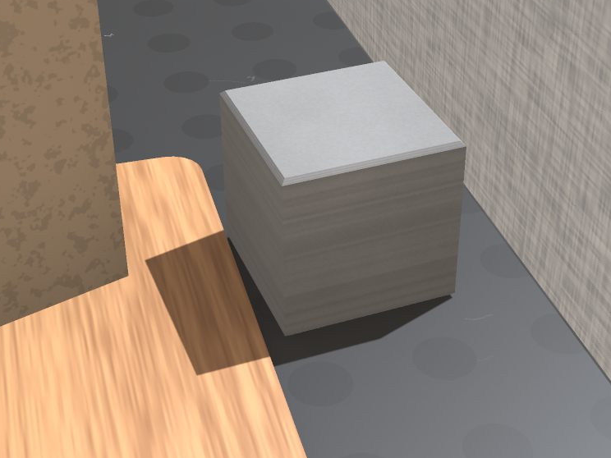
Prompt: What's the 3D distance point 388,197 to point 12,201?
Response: Roughly 3 inches

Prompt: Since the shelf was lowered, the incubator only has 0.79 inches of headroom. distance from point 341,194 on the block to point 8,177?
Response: Roughly 3 inches

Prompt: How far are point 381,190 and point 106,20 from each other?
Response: Roughly 8 inches

